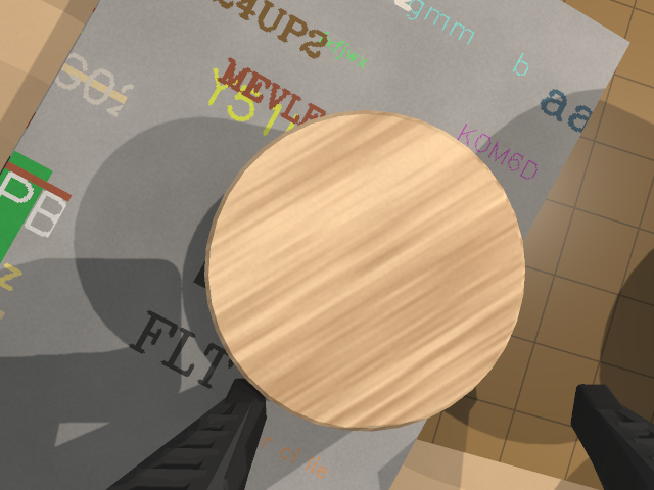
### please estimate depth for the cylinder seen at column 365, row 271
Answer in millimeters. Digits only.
94

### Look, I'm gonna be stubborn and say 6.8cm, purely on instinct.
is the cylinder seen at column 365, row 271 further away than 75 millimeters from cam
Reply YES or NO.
YES

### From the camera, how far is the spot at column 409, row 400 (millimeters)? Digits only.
95

